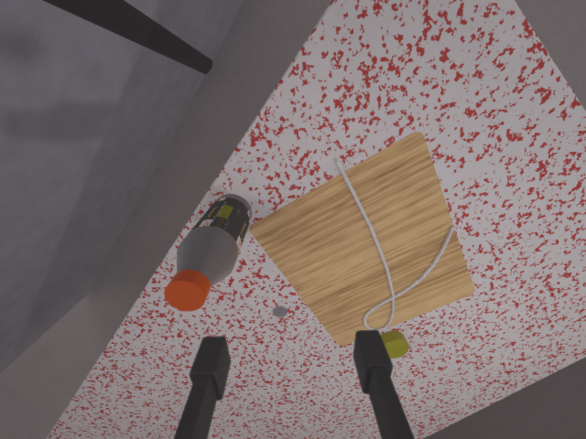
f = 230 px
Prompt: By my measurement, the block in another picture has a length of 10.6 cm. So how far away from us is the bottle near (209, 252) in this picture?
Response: 19.2 cm

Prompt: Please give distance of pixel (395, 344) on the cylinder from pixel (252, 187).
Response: 36.7 cm

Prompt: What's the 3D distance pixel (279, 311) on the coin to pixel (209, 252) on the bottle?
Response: 24.1 cm

